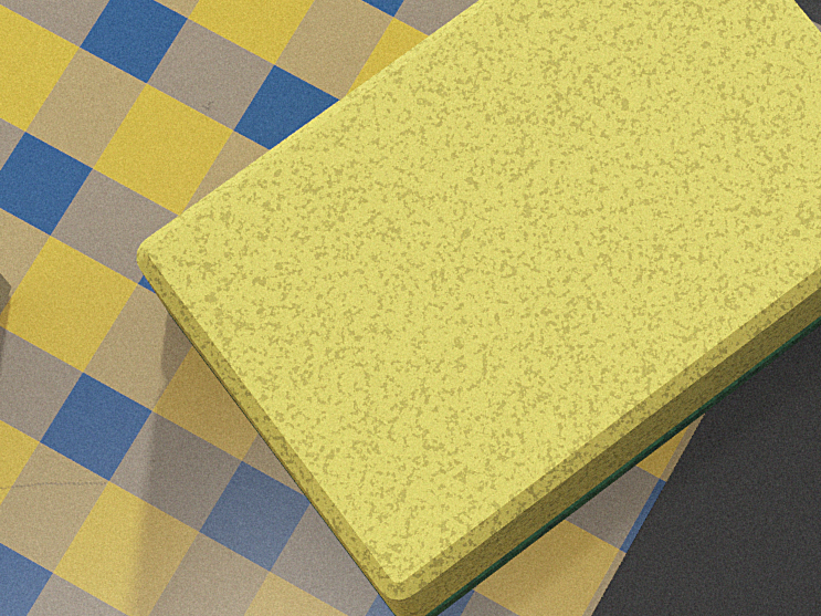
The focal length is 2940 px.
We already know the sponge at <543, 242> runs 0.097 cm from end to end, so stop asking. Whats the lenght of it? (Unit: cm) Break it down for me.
0.097 cm can't be right, so I'll go by the picture.
Distance ≈ 41.2 cm
Edges: (268, 445), (819, 31)
Apparent size = √((819 − 268)² + (445 − 31)²) = 689 px
Physical size = distance × apparent size / focal length = 41.2 × 689 / 2940 = 9.7 cm
